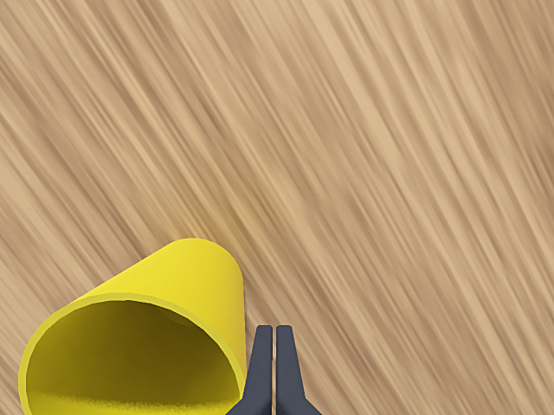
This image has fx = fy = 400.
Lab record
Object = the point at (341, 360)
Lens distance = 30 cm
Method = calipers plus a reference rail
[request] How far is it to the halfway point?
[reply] 15 cm
